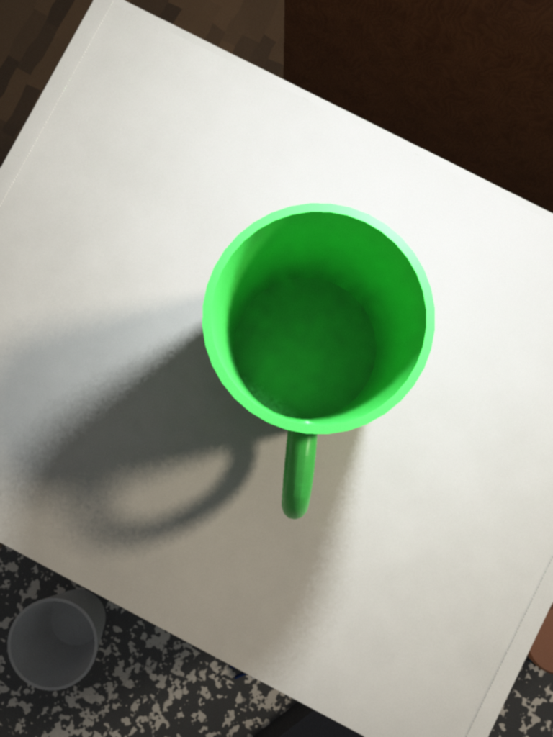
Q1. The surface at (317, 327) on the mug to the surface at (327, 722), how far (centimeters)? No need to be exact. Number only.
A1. 54

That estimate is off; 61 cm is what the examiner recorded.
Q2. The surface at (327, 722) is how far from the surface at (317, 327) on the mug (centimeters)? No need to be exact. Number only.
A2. 61

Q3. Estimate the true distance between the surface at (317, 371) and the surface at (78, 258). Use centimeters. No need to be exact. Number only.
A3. 16

